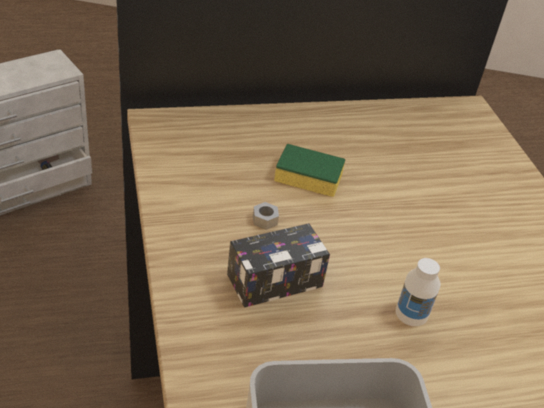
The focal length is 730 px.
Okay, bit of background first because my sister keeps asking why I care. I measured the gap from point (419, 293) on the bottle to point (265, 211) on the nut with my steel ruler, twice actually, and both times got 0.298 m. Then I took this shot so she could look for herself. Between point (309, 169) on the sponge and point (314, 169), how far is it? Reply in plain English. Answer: A string stretched from point (309, 169) on the sponge to point (314, 169) would measure 0.008 m.
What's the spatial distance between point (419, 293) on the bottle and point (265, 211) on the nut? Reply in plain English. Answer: As the crow flies, point (419, 293) on the bottle to point (265, 211) on the nut is 0.298 m.
